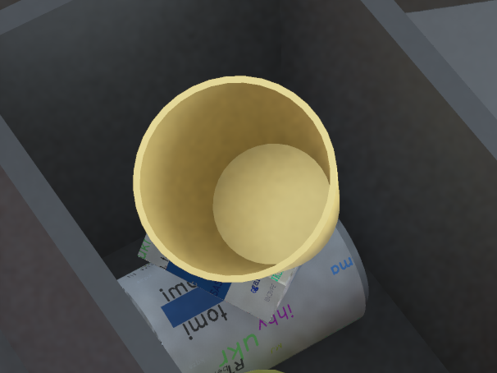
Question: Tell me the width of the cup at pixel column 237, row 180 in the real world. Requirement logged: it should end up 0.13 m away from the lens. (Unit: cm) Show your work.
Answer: Depth ~ 95.2 cm
Edge pixels: (135, 195), (335, 162)
Apparent size = sqrt((335 - 135)**2 + (195 - 162)**2) = 203 px
Focal length ~ 2190 px
Physical size = depth * apparent size / focal length = 95.2 * 203 / 2190 = 8.8 cm
